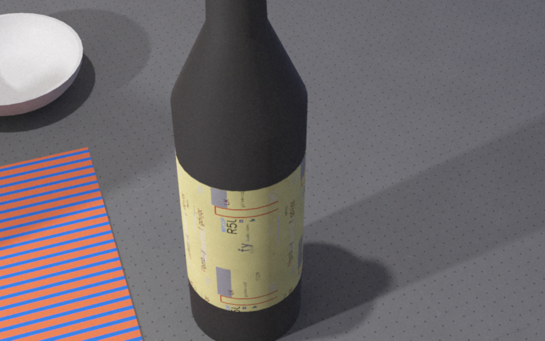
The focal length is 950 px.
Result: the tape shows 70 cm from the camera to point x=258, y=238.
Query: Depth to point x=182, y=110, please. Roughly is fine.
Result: approx. 64 cm
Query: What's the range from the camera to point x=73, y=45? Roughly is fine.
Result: approx. 104 cm
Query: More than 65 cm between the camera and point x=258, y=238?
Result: yes
